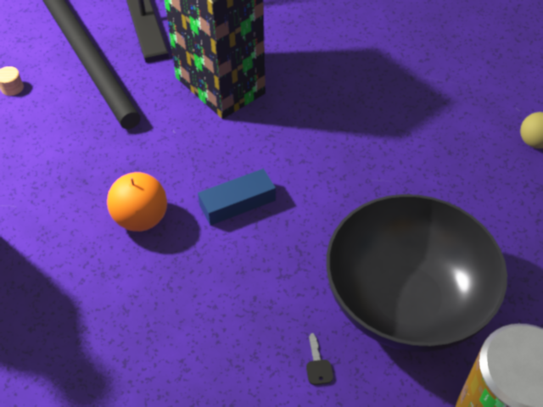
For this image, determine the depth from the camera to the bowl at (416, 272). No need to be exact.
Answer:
29 in.
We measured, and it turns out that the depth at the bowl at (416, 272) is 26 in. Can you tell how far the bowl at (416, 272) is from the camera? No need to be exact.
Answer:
26 in.
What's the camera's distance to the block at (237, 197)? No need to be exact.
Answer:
27 in.
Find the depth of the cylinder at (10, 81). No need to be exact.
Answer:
31 in.
